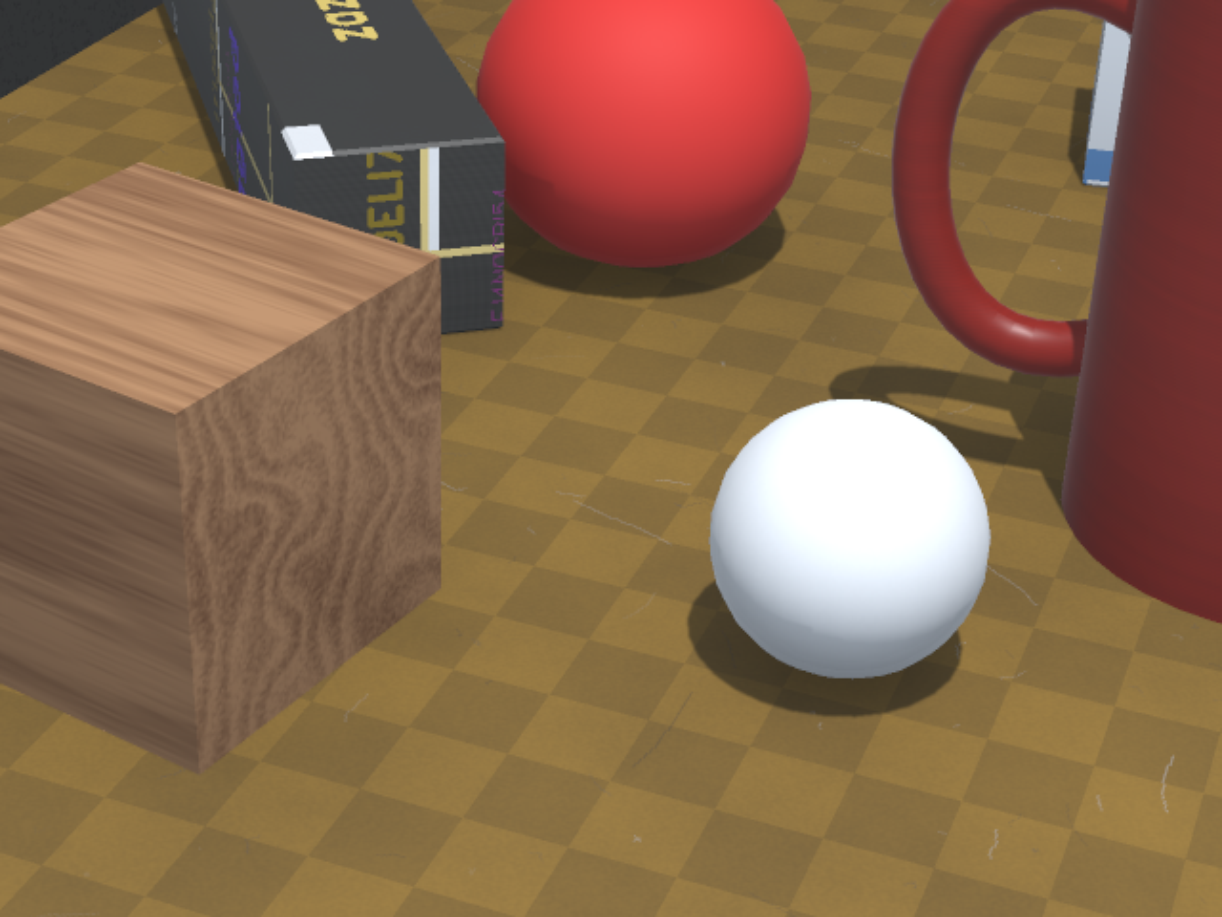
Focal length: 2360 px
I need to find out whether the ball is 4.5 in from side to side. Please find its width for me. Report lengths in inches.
Width-wise, the ball comes in at 1.6 in.

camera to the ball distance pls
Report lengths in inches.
The distance between the lens and the ball is 13.4 in.

